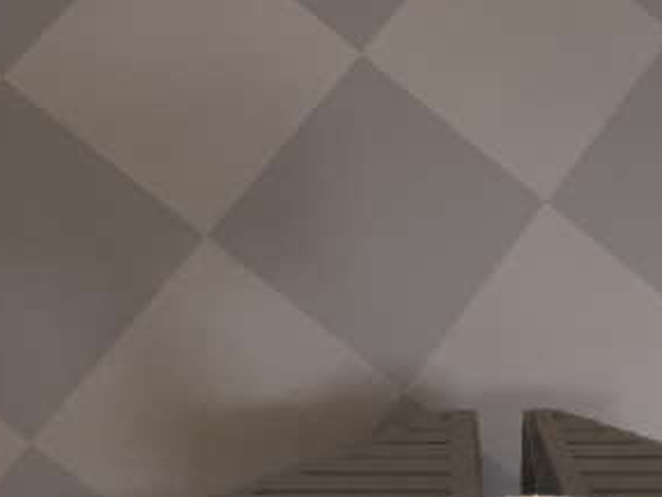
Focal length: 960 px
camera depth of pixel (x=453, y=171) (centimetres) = 17.7
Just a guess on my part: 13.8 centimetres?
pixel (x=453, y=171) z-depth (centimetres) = 17.7
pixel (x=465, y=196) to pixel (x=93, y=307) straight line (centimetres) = 6.8
